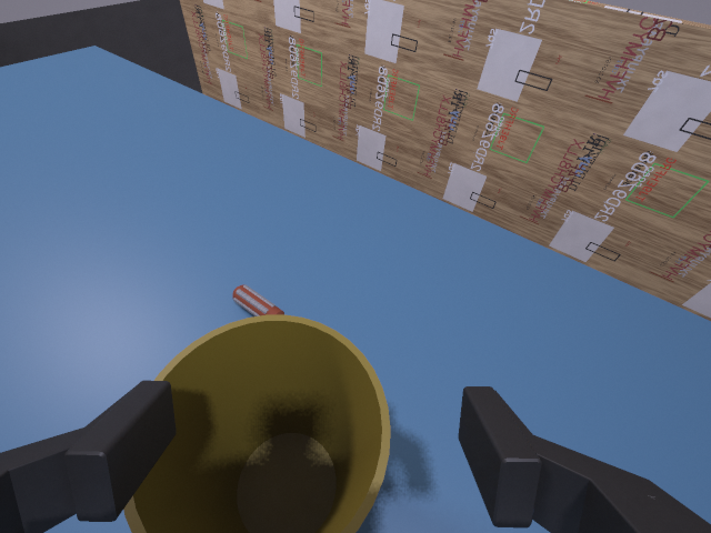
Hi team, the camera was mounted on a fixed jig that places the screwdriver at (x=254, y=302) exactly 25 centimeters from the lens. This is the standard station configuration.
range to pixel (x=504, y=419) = 8.6 centimeters
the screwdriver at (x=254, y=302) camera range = 25 centimeters
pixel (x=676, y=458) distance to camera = 21.4 centimeters
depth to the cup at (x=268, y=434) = 19.8 centimeters
